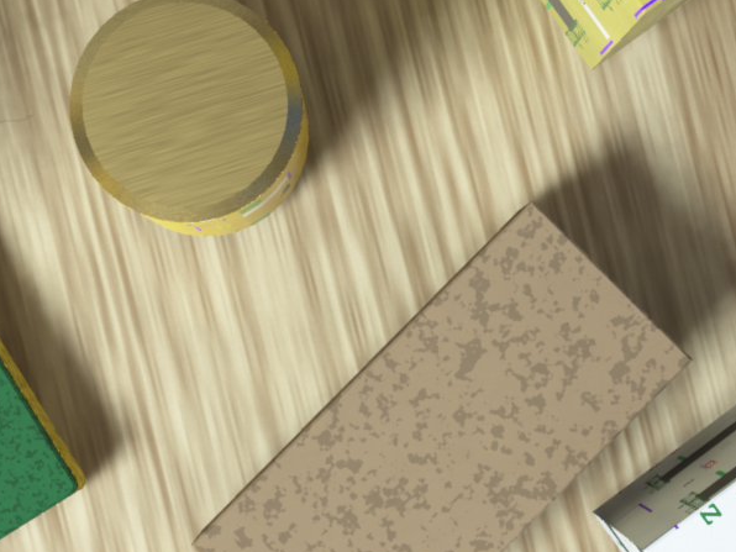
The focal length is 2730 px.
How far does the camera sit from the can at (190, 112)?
roughly 76.8 cm
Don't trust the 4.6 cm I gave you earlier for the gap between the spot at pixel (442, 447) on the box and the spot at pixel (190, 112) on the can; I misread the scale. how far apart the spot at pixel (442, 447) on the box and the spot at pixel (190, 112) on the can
roughly 13.4 cm
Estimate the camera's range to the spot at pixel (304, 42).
roughly 89.1 cm
